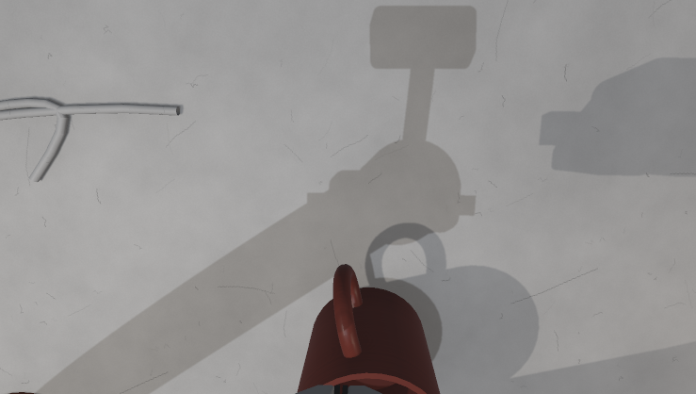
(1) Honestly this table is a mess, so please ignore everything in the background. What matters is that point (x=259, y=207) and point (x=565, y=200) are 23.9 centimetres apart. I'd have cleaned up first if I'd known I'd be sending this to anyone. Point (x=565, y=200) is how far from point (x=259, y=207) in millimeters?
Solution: 239 millimeters.
